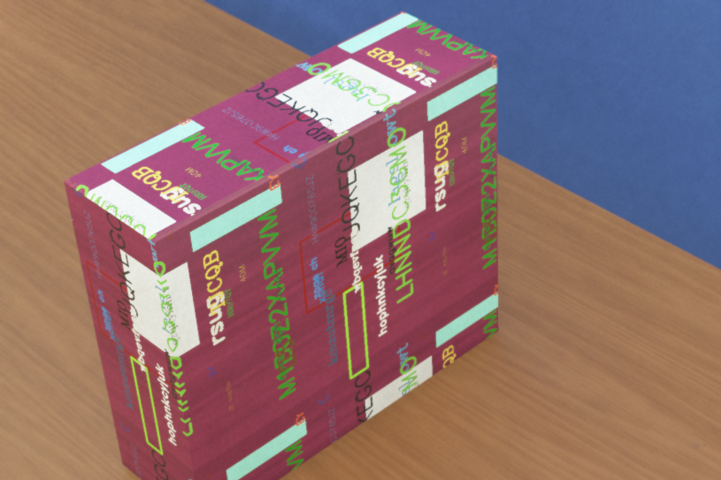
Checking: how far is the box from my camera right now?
12.5 in

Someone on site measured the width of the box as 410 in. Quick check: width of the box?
About 3.7 in, going by the photo. Is 410 in a typo?

